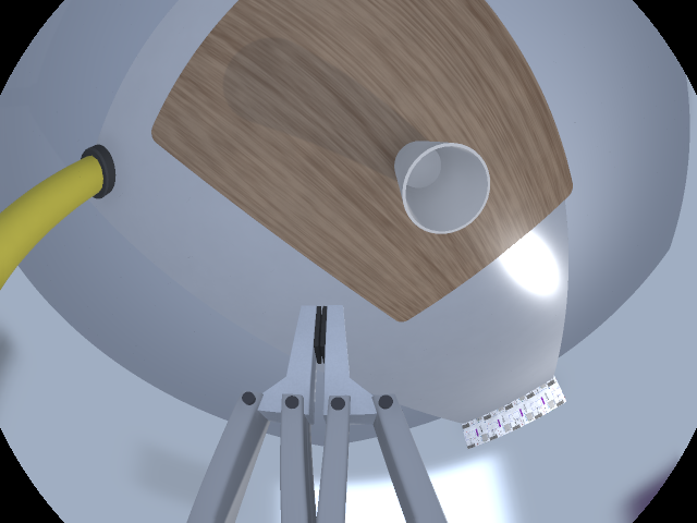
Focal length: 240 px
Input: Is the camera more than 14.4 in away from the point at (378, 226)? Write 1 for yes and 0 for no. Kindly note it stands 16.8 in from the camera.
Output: 1
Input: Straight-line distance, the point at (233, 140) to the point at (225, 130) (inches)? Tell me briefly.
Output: 0.9 in
